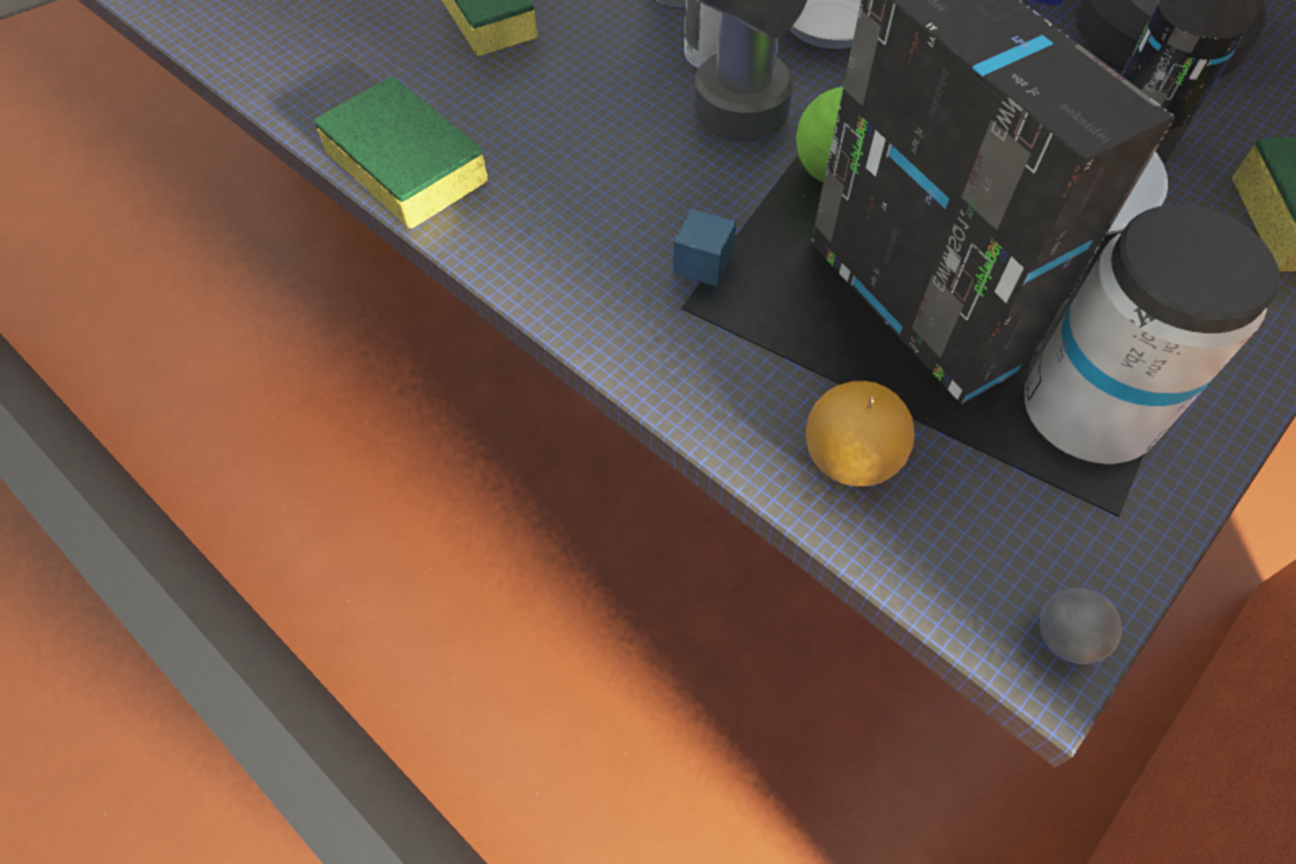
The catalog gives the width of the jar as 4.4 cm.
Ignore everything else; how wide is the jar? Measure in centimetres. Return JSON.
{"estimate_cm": 4.4}
